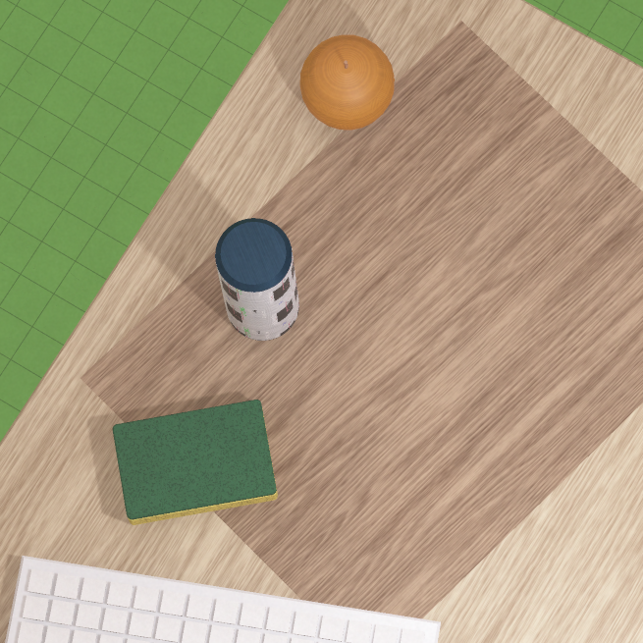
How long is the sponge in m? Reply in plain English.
My estimate is 0.11 metres.
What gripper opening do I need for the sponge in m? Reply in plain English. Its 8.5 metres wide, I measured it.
I think there's been a mix-up: it looks like 0.07 metres, not 8.5 metres.
